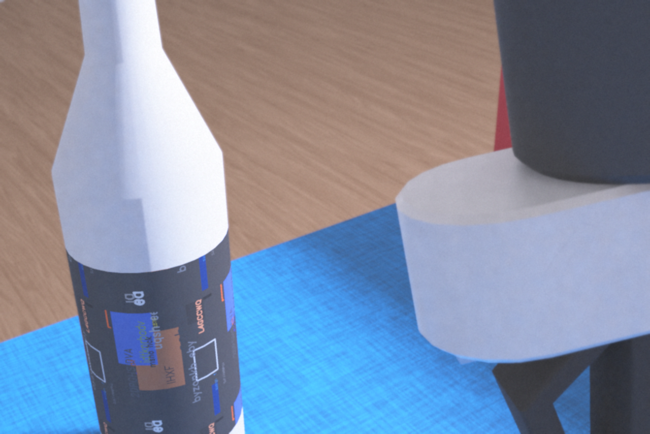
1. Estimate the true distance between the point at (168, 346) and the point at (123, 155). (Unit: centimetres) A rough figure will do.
Approx. 9 centimetres
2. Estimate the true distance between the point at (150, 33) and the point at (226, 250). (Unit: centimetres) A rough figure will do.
Approx. 11 centimetres
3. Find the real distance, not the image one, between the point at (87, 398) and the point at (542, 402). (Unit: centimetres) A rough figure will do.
Approx. 37 centimetres
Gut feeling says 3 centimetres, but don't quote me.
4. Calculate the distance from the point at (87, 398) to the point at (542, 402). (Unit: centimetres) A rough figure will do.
Approx. 37 centimetres
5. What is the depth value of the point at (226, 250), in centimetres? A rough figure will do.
Approx. 39 centimetres
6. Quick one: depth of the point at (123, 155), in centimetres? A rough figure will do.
Approx. 34 centimetres
